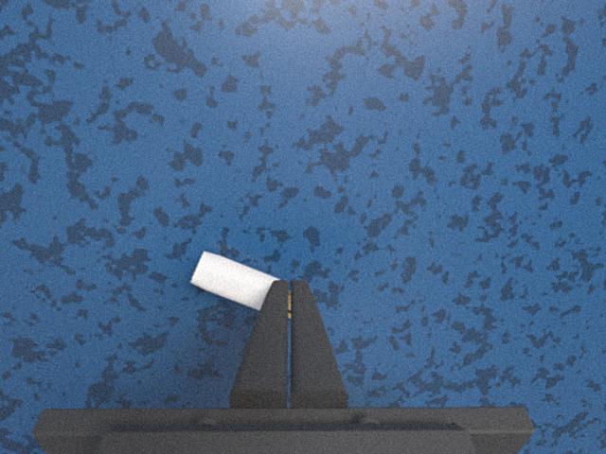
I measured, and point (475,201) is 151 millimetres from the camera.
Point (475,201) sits 151 millimetres from the camera.
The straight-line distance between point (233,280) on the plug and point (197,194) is 32 millimetres.
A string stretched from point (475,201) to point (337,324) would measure 71 millimetres.
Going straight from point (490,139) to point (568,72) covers 35 millimetres.
